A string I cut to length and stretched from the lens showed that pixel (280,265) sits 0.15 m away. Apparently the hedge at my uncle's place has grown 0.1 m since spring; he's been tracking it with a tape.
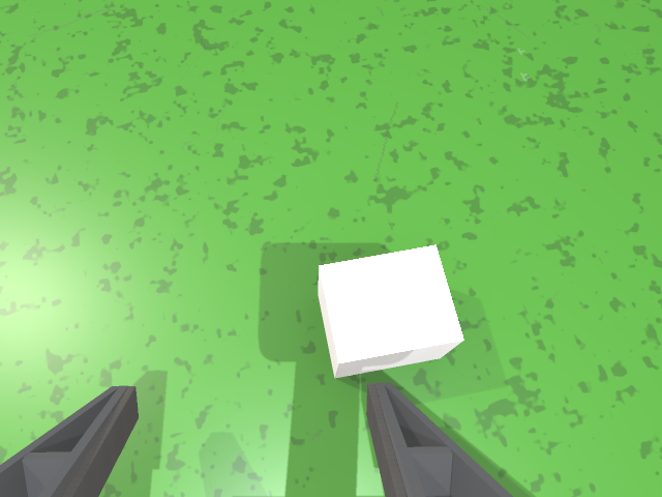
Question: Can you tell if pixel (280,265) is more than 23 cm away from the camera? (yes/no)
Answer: No

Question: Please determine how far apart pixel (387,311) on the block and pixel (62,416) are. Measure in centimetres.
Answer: ~8.9 cm

